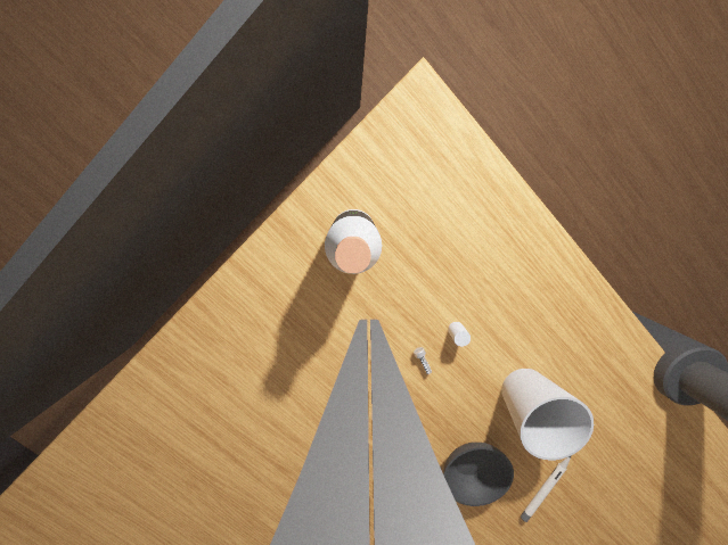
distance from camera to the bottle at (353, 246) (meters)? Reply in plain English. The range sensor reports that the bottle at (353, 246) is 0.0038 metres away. About 0.294 metres, going by the photo. Is 0.0038 metres a typo?
